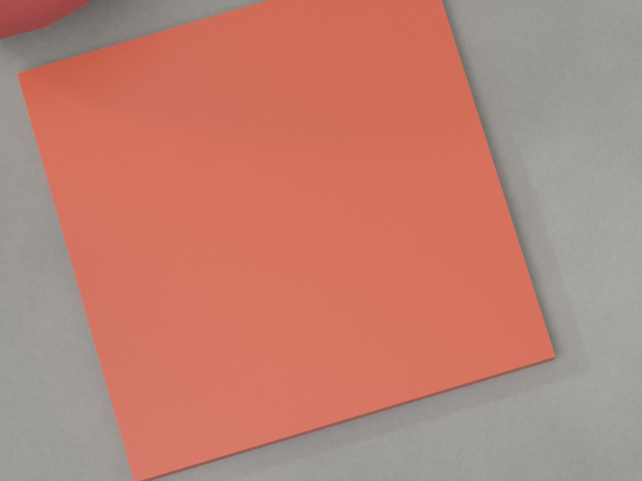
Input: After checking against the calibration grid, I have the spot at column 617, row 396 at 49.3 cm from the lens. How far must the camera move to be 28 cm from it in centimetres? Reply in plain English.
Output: Going by the figure you gave, it's 21.3 cm.
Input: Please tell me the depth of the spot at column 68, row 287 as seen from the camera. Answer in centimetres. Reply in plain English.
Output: The camera is 49.8 cm from the spot at column 68, row 287.
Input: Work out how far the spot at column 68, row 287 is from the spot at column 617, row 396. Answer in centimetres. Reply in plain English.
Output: 9.6 cm
